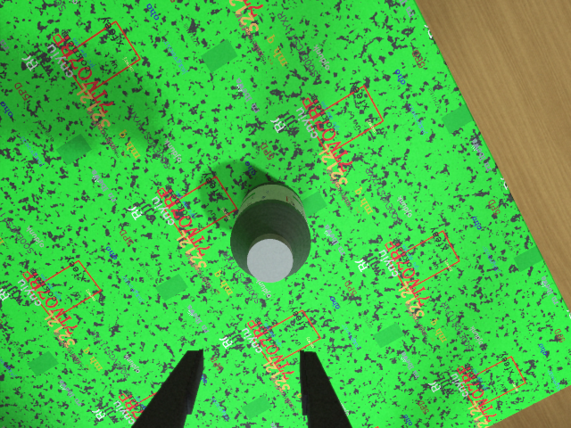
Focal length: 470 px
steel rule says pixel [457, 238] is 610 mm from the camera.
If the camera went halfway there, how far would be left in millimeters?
305 mm
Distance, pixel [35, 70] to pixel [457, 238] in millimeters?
562 mm
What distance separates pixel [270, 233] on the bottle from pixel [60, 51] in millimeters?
347 mm
